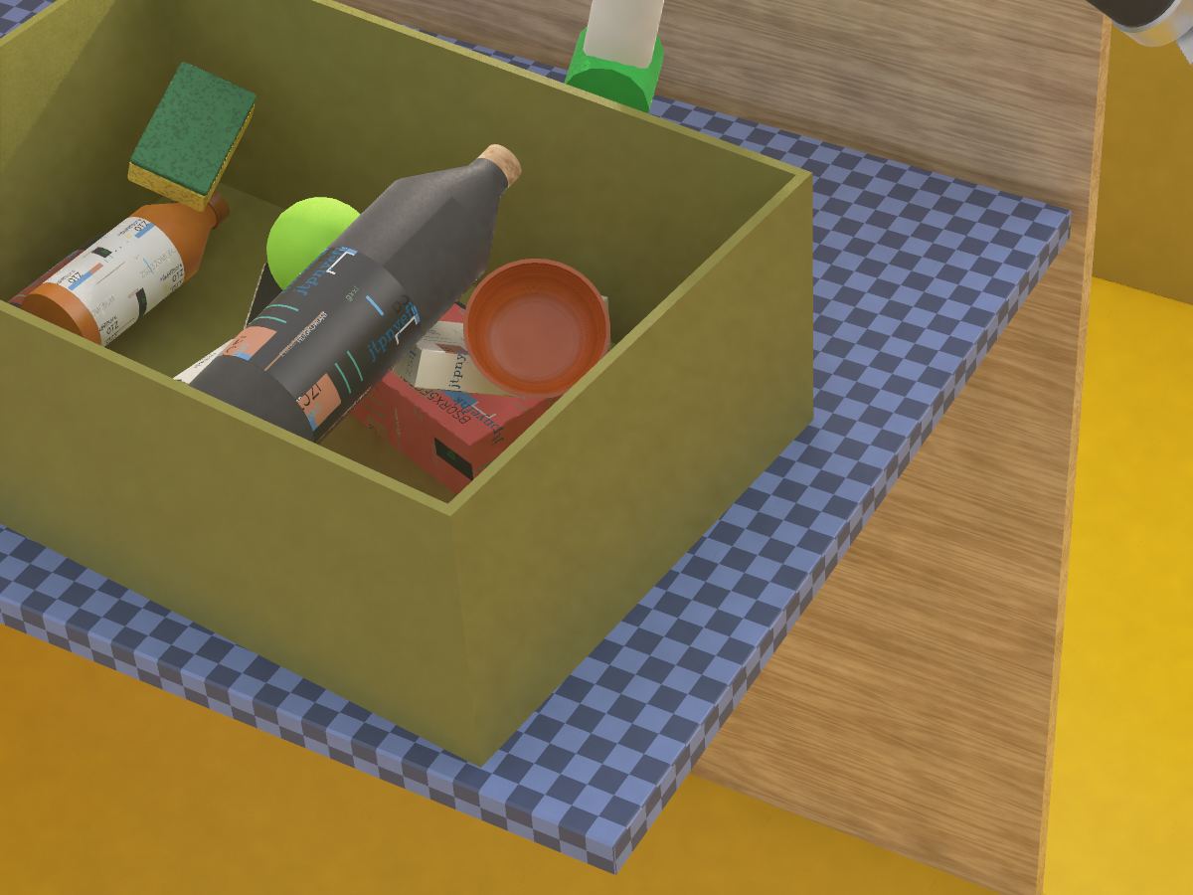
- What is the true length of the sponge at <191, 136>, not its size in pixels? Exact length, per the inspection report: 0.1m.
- 0.1m, as you mentioned.
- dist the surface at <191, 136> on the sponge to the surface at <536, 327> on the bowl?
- Straight line: 0.35m.
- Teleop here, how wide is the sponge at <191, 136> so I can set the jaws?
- 0.06m wide.
